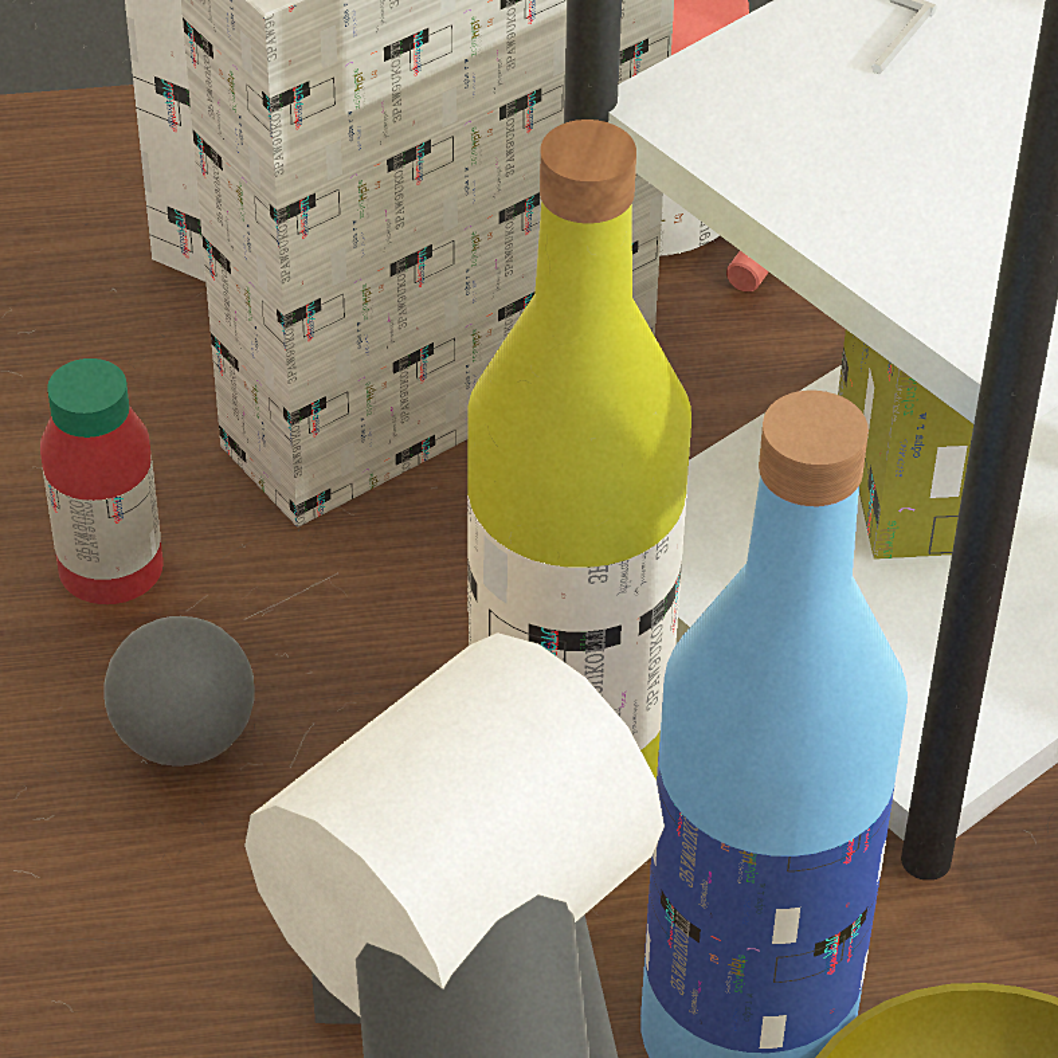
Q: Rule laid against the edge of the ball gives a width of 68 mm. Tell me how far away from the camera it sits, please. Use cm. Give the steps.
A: Physical size = 6.8 cm (given)
Edges: (126, 638), (232, 743)
Size in pixels = sqrt((232 - 126)**2 + (743 - 638)**2) = 149 px
Focal length ~ 3020 px
Distance = focal length * physical size / size in pixels = 3020 * 6.8 / 149 = 137.8 cm
